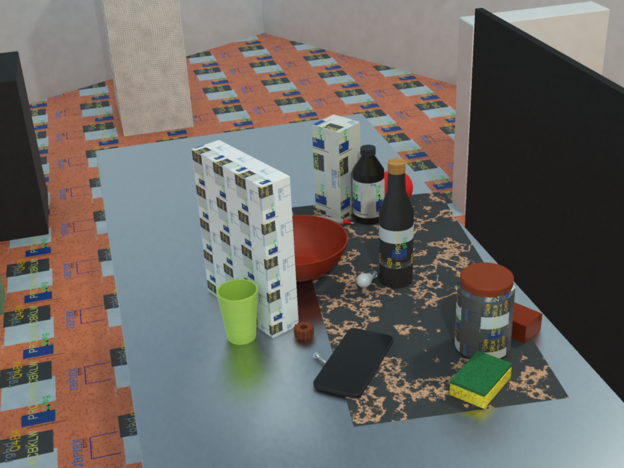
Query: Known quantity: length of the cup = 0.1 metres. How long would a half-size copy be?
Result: That would be 0.05 metres.
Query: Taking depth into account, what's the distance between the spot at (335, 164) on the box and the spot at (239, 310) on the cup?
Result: I get 0.44 metres.
